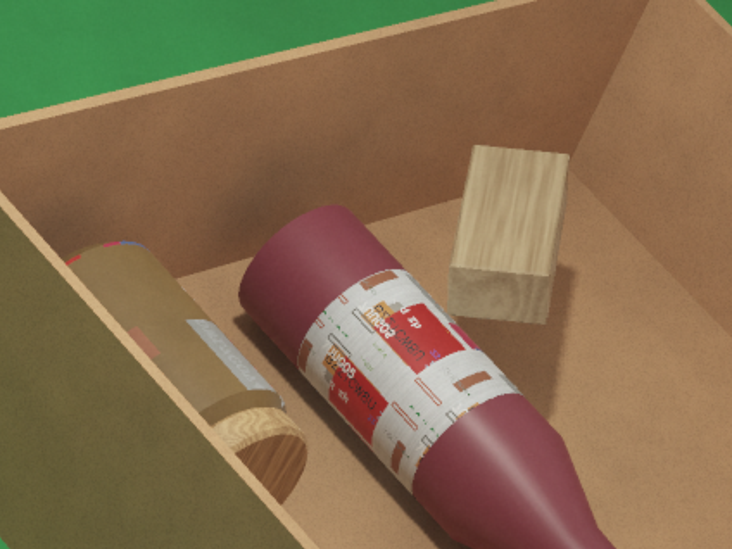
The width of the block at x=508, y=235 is 0.04 m.
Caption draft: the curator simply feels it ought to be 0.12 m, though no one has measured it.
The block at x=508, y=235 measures 0.04 m across.
